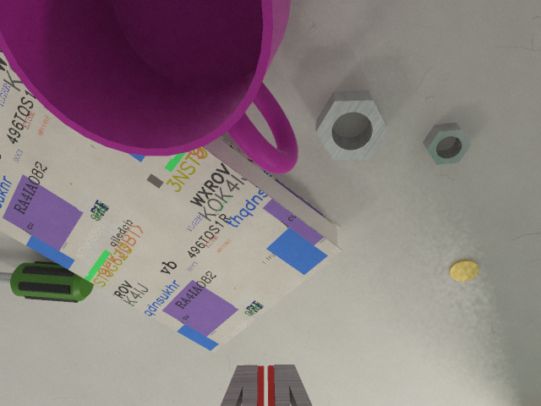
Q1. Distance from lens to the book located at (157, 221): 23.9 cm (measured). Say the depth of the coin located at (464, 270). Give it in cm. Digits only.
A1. 26.3

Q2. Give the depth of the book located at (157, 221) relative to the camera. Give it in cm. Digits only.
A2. 23.9

